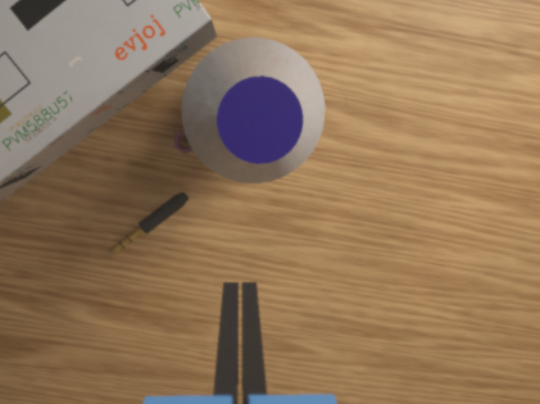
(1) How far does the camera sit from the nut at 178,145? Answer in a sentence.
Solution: I'd estimate 38.4 cm.
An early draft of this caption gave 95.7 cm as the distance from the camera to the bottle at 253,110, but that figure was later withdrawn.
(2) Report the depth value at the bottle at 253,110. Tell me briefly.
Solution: 18.3 cm.
